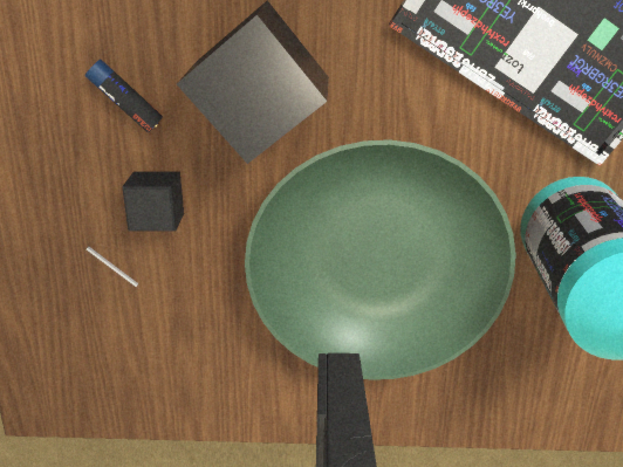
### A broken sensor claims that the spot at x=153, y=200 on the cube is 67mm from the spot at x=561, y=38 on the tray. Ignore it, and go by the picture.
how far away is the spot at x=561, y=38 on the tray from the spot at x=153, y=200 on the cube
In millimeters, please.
approximately 267 mm

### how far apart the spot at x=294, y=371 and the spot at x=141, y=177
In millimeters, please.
approximately 186 mm

